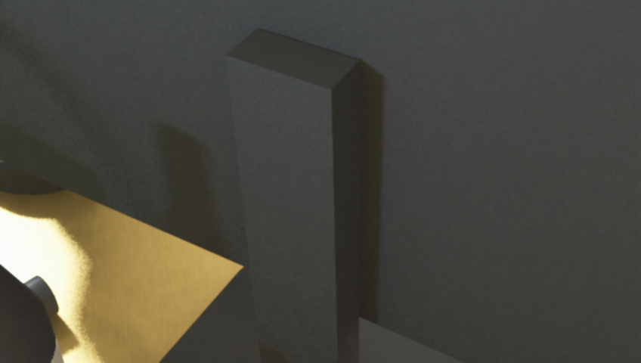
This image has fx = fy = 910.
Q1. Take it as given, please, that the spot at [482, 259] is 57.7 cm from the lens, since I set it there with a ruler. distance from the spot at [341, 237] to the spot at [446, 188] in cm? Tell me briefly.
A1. I get 8.1 cm.

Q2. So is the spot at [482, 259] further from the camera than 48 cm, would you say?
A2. yes

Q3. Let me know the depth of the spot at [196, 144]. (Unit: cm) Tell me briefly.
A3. That's 66.2 cm.

